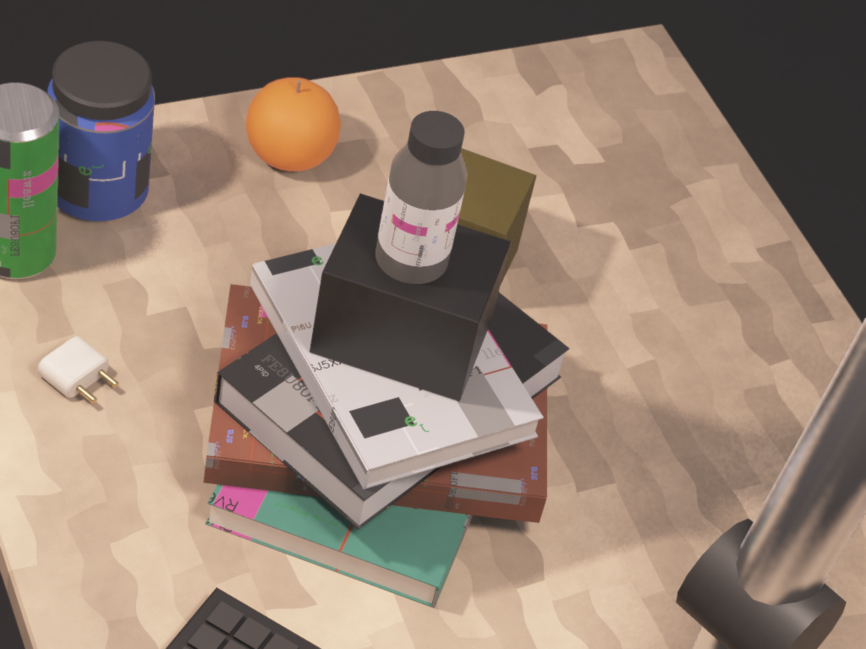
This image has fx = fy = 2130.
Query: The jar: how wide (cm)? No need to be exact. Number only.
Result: 6
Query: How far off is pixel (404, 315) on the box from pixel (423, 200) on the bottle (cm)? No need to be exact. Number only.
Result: 8
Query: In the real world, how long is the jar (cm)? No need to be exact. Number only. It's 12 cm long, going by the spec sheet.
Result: 12
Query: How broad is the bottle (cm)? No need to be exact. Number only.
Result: 4
